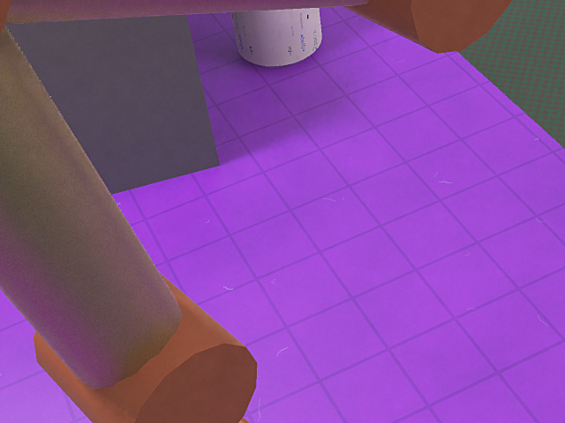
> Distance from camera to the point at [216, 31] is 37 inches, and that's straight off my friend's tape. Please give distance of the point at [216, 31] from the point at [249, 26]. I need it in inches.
3.6 inches
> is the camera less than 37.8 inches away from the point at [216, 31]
yes
